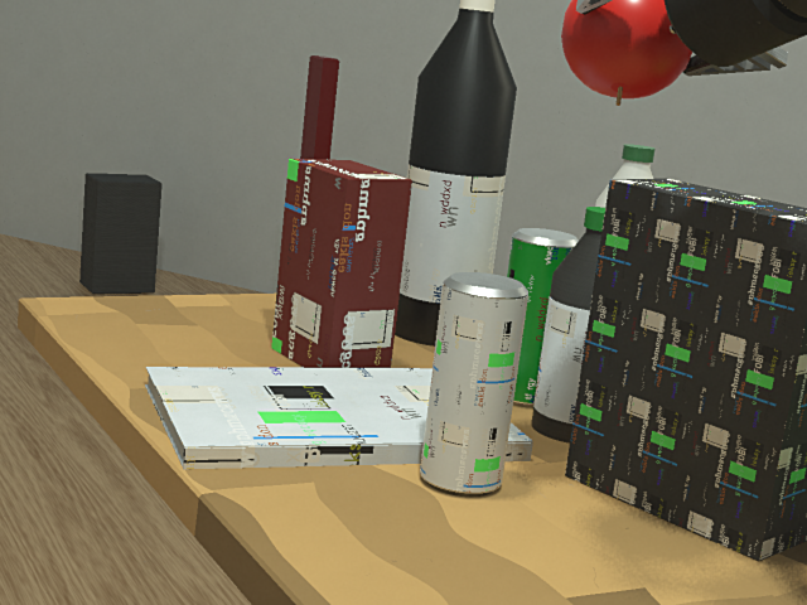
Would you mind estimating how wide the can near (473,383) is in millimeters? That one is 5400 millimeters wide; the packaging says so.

About 51 millimeters, going by the photo. Is 5400 millimeters a typo?

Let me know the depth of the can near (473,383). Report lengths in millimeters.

756 millimeters.

